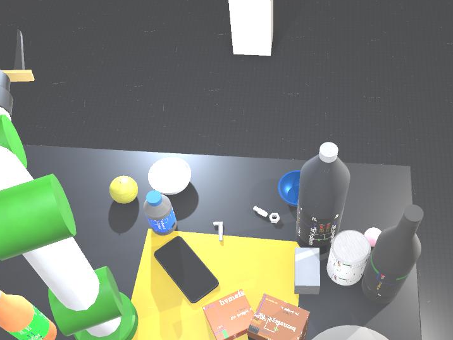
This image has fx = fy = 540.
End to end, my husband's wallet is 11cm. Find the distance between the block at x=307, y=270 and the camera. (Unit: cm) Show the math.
Physical span ~ 9.2 cm
Endpoints: (307, 247), (307, 294)
Span in the image = 294 - 247 = 47 px
Distance from the camera = focal length * physical span / span in the image = 540 * 9.2 / 47 = 105.7 cm
